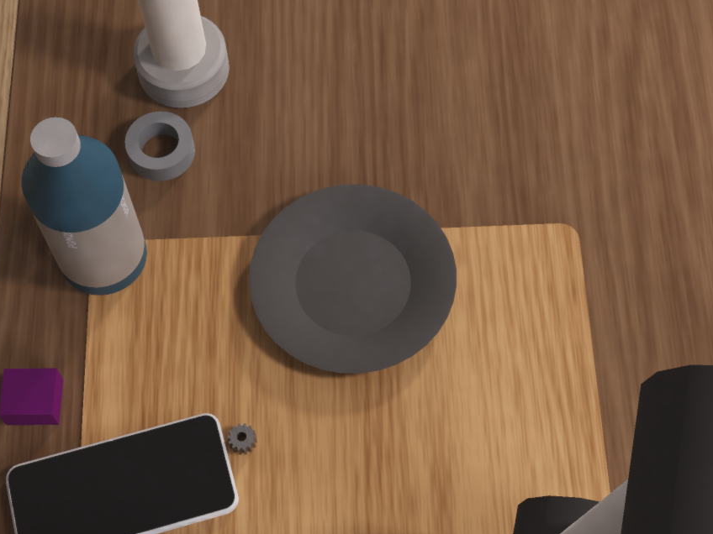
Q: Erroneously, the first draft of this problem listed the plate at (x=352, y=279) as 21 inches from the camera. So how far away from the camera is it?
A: 41.1 inches
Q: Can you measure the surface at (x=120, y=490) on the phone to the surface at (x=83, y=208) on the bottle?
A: 8 inches
